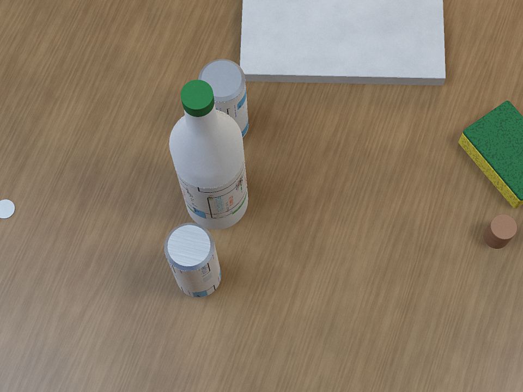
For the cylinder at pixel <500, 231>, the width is 2.9 centimetres.
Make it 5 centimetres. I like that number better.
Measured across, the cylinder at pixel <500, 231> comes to 2.9 centimetres.
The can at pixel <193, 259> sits 97.9 centimetres from the camera.
